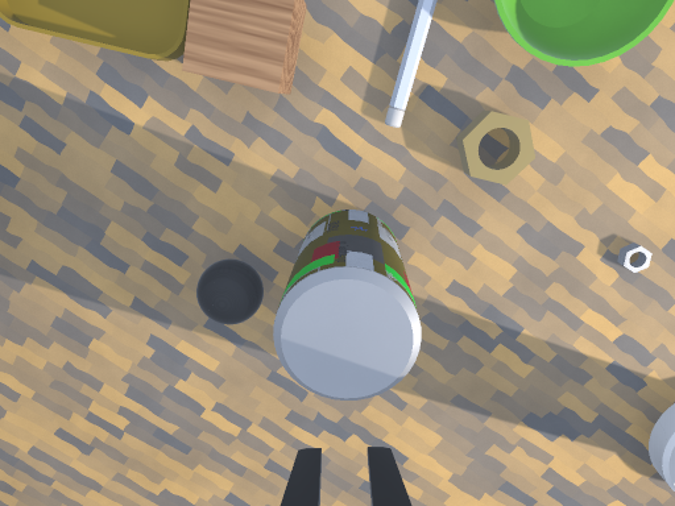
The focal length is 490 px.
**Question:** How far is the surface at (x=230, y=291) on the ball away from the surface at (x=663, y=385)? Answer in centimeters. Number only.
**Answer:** 31.4

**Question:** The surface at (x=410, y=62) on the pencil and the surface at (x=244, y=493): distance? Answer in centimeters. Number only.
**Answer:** 34.5

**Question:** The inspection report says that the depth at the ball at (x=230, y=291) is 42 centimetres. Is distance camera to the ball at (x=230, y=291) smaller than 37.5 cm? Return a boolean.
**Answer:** False

